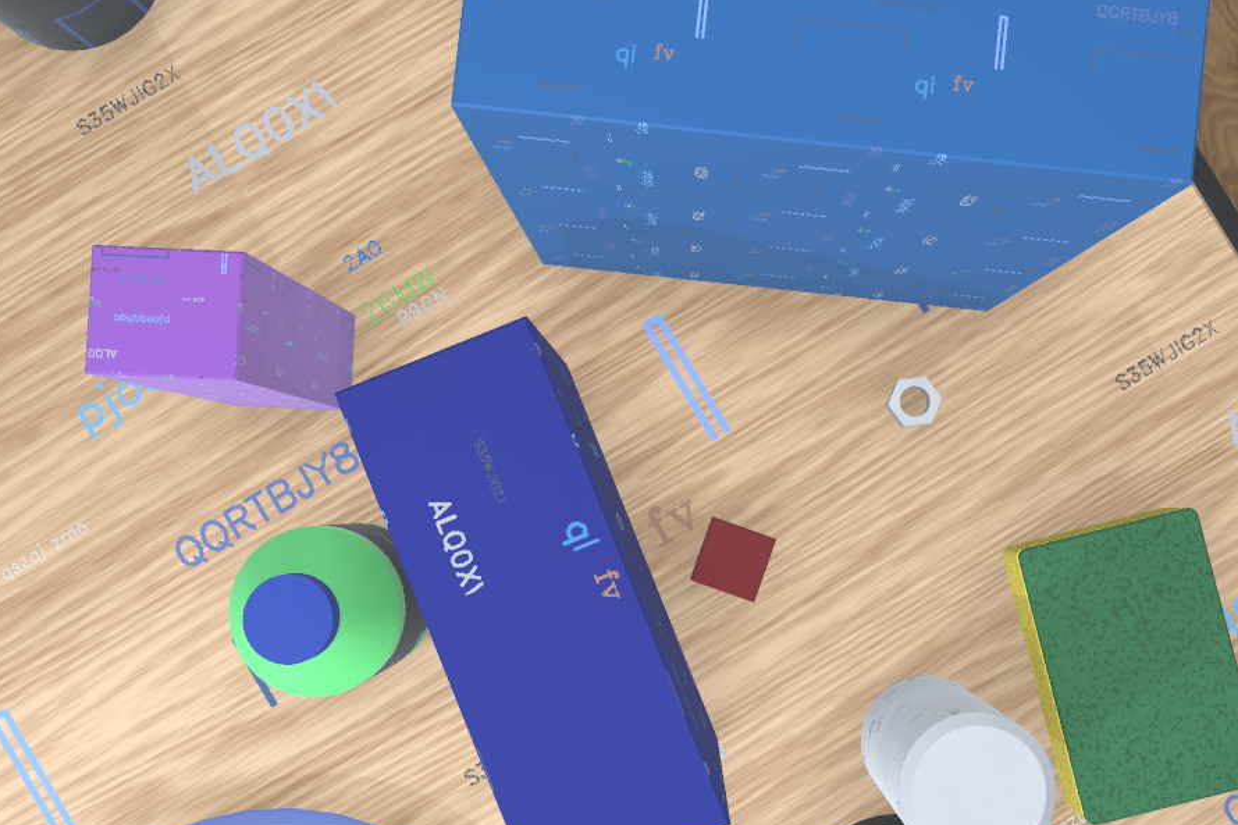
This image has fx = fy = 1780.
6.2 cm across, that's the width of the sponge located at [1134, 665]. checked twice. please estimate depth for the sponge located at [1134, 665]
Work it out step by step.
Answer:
Actual size ≈ 6.2 cm (given)
Endpoints: (1038, 689), (1229, 640)
Size in pixels = √((1229 − 1038)² + (689 − 640)²) = 197 px
Depth = focal length × actual size / size in pixels = 1780 × 6.2 / 197 = 56.0 cm
